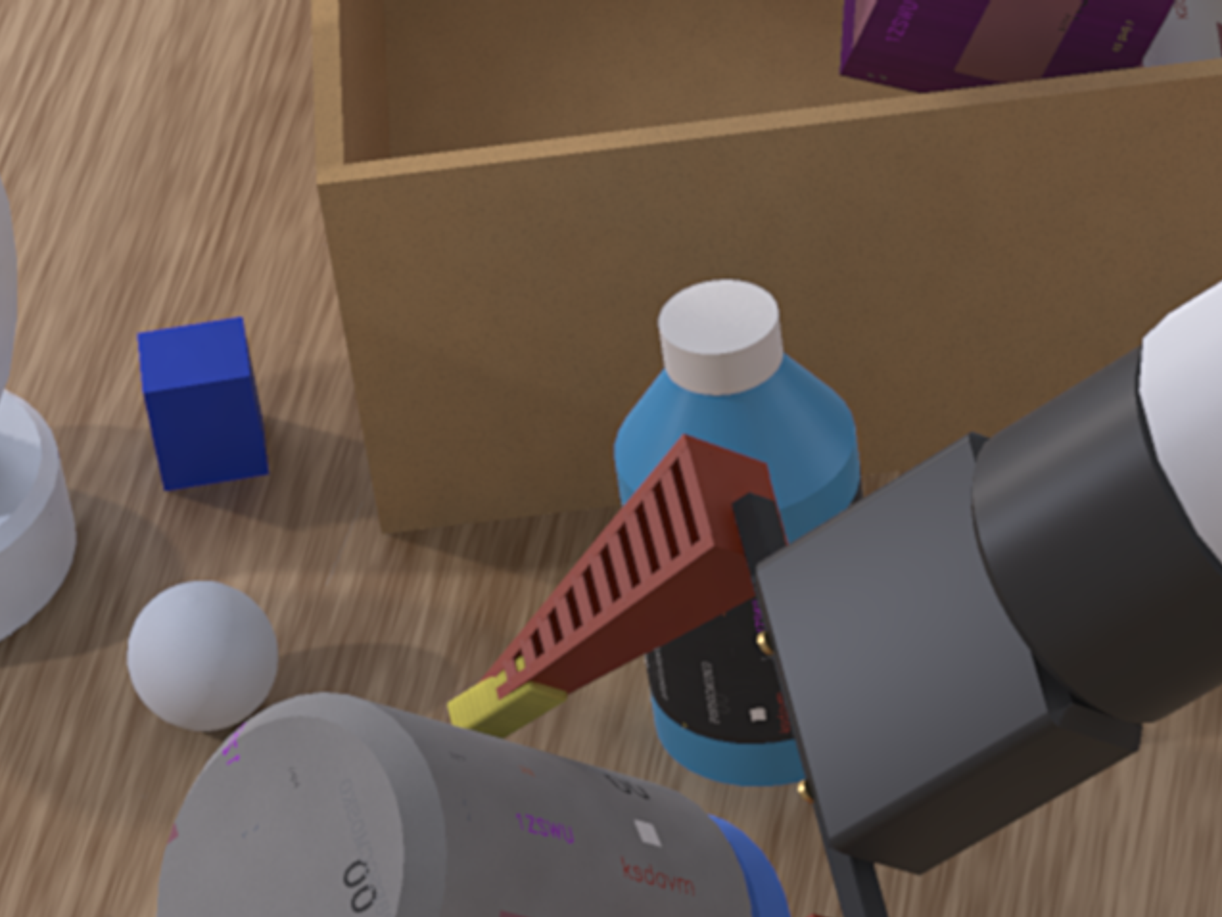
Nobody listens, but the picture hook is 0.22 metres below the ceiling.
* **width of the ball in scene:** 0.04 metres
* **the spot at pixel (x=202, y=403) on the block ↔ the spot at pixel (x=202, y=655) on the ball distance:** 0.11 metres
